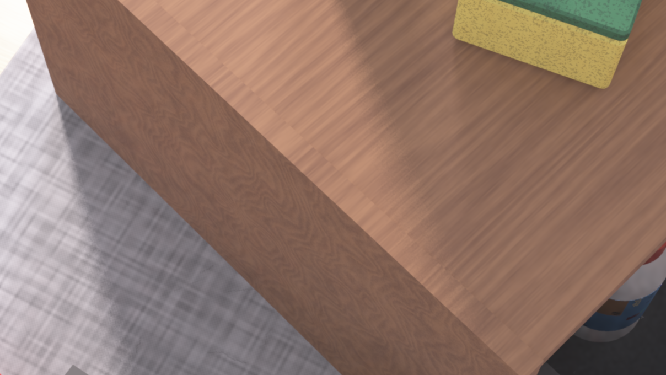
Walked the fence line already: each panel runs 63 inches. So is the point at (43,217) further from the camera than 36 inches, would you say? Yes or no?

no

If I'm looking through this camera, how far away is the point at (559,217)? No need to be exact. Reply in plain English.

Roughly 19 inches.

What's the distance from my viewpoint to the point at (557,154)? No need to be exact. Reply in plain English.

The depth is 20 inches.

